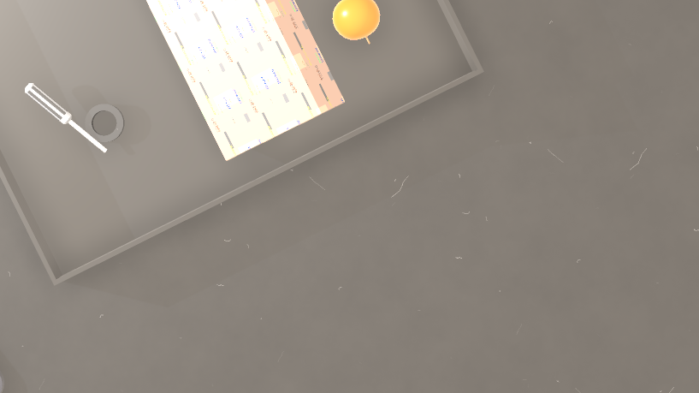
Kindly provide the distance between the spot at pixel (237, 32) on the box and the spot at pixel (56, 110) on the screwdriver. about 0.26m
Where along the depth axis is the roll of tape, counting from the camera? about 2.52m
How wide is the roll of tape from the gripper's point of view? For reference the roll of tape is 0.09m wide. 0.09m
